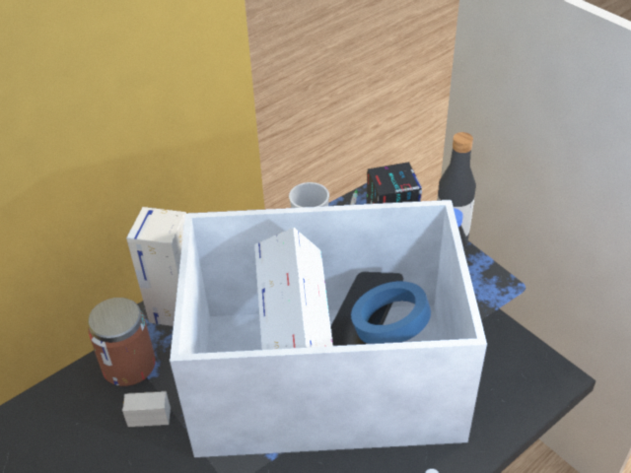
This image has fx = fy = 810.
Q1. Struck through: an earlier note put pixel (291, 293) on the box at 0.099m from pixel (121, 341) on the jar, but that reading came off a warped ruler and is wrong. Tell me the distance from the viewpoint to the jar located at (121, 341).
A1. 1.138m

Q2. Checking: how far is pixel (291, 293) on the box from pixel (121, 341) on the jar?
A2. 0.266m

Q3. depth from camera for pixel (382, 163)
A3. 2.606m

